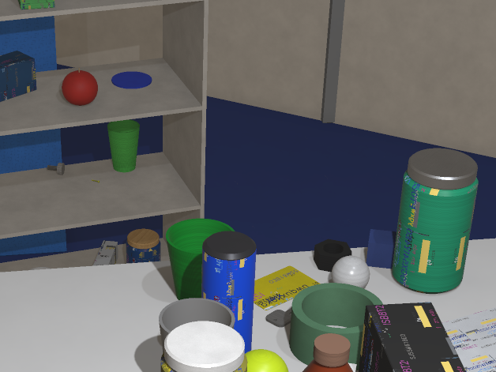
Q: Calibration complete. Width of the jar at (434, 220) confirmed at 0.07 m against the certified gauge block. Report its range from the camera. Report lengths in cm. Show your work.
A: Real size ≈ 7.0 cm, as given
Opposite edges: (399, 215), (470, 226)
Size in the image = √((470 − 399)² + (226 − 215)²) = 72 px
Focal length ≈ 1230 px
Distance from the camera = focal length × real size ÷ size in the image = 1230 × 7.0 ÷ 72 = 119.6 cm
